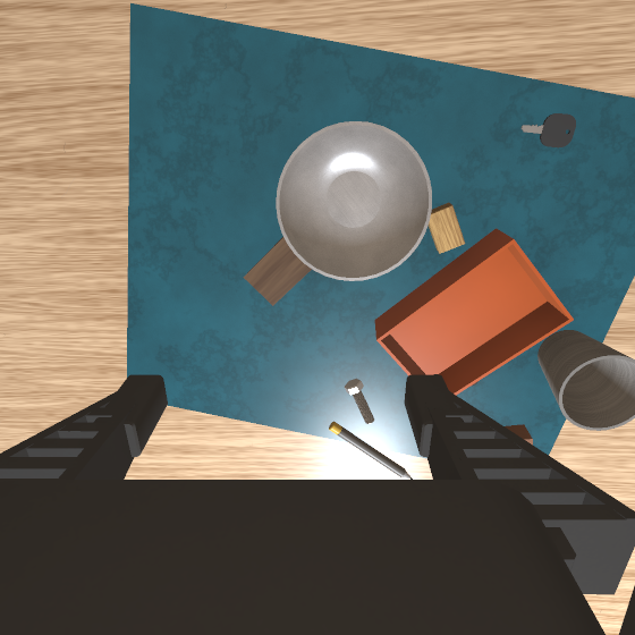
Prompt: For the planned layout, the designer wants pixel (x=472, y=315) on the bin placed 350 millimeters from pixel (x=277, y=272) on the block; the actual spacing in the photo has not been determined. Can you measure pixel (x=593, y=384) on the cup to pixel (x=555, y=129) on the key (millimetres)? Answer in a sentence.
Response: The segment joining pixel (x=593, y=384) on the cup and pixel (x=555, y=129) on the key has a length of 255 millimeters.

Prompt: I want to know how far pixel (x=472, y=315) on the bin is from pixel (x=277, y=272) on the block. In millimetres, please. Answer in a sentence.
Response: From pixel (x=472, y=315) on the bin to pixel (x=277, y=272) on the block it is 211 millimeters.

